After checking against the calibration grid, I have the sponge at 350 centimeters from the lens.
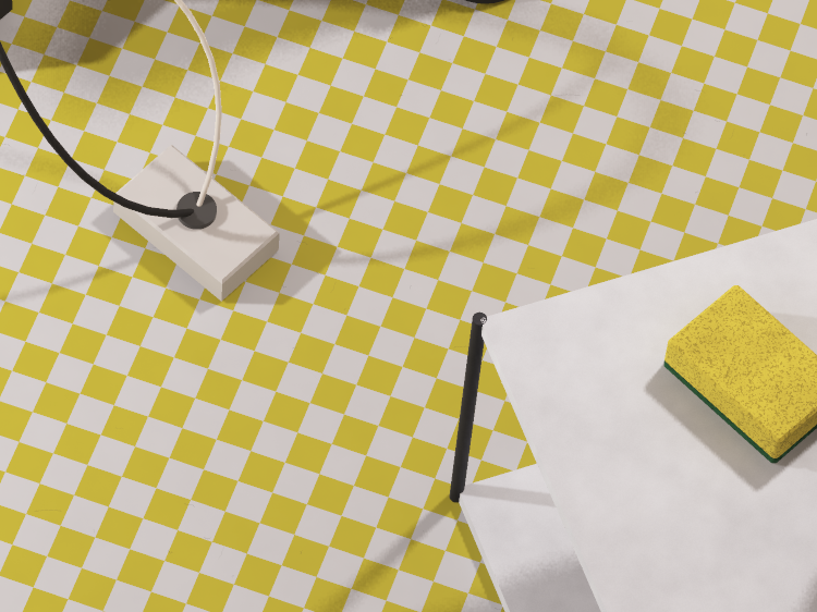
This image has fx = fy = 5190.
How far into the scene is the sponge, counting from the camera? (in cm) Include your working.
Distance = 350.0 cm (given)
No estimate is needed, so the answer is 350.0 cm.
